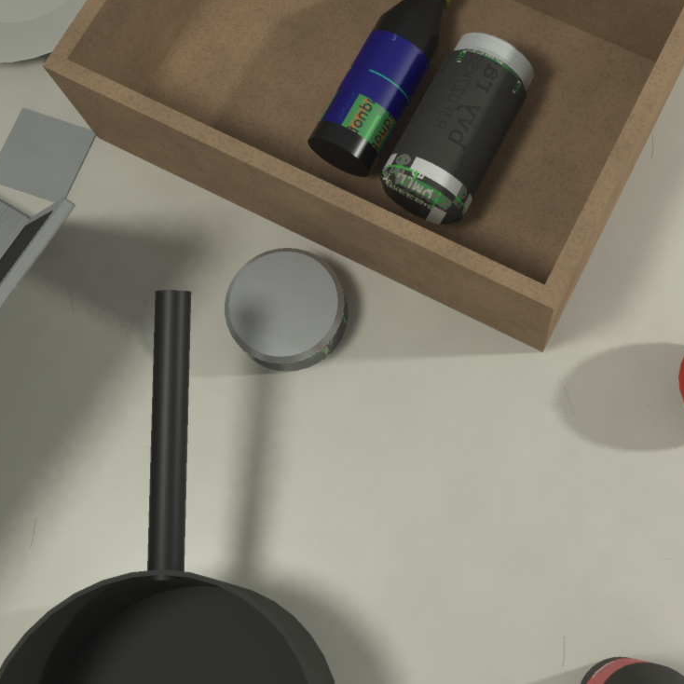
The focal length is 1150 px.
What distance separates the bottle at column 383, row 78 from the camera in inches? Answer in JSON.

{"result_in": 33.1}

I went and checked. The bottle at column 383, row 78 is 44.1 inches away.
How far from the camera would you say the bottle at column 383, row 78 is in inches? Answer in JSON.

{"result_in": 44.1}

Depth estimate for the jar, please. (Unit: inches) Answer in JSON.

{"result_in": 42.5}

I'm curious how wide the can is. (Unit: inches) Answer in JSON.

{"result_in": 4.4}

